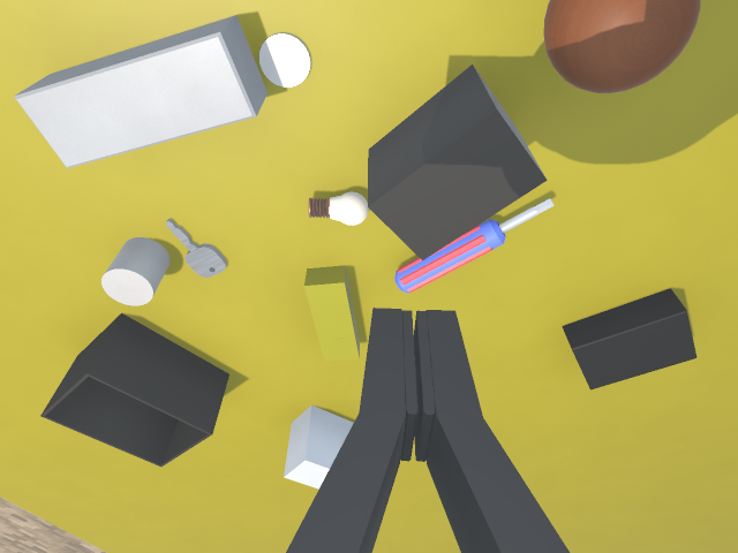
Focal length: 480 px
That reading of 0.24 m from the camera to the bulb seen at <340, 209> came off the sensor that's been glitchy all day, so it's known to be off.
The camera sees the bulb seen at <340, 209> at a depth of 0.269 m.
